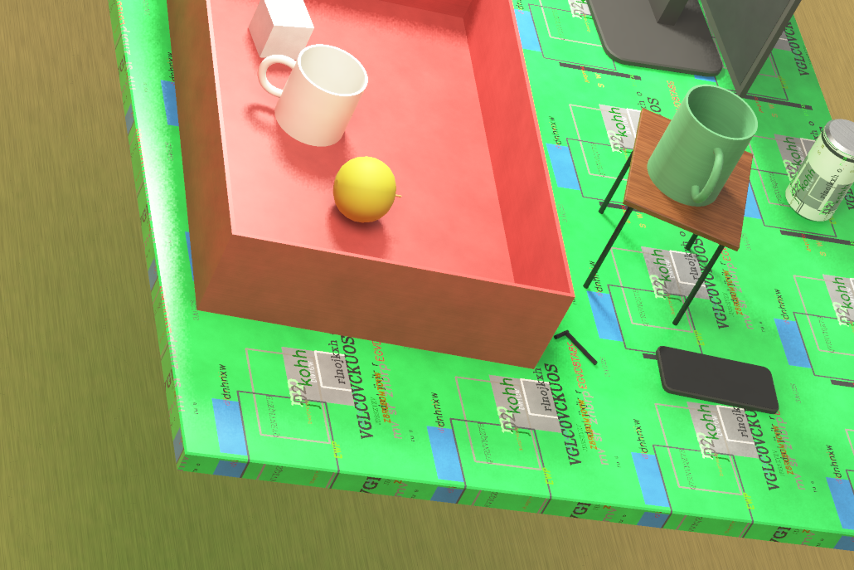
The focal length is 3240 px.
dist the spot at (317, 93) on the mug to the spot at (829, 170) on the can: 0.67 meters
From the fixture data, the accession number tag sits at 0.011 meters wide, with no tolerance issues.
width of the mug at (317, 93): 0.12 meters
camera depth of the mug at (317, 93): 3.73 meters
